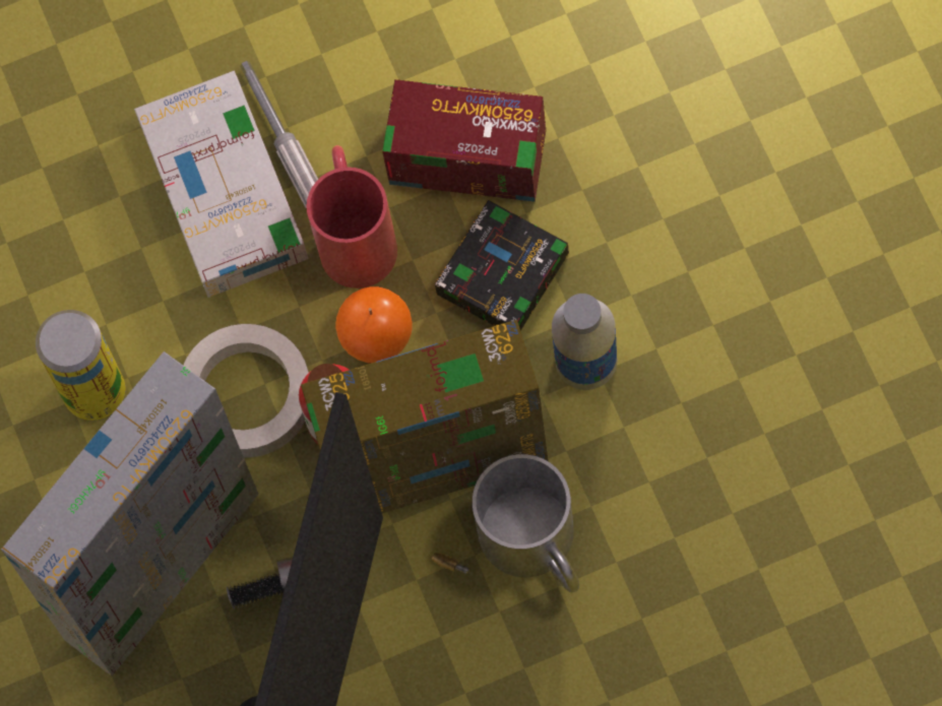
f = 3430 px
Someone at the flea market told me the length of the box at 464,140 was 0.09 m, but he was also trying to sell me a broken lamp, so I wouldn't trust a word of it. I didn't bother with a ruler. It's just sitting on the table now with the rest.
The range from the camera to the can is 2.73 m.
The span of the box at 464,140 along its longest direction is 0.13 m.
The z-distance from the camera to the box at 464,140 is 2.83 m.
